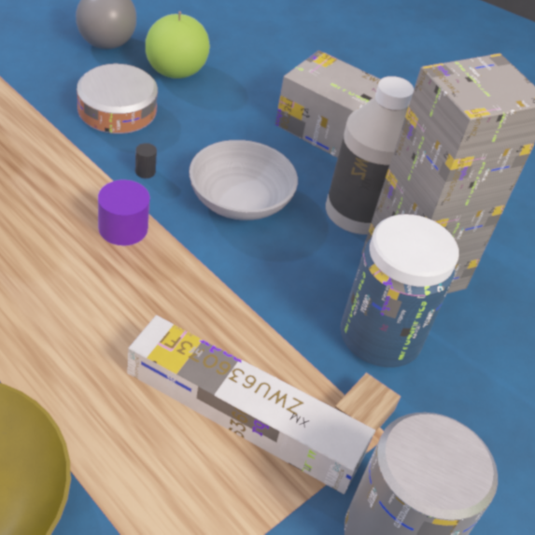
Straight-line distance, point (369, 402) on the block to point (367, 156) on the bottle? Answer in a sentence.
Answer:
A straight line from point (369, 402) on the block to point (367, 156) on the bottle would be 223 mm long.
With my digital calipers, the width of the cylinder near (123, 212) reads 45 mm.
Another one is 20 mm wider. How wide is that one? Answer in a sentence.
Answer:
Going by the figure you gave, it's 65 mm.
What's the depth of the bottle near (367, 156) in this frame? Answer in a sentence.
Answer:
The z-distance from the camera to the bottle near (367, 156) is 742 mm.
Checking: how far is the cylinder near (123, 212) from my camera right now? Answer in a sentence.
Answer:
The range from the camera to the cylinder near (123, 212) is 750 mm.
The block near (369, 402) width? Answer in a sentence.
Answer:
Measured across, the block near (369, 402) comes to 34 mm.
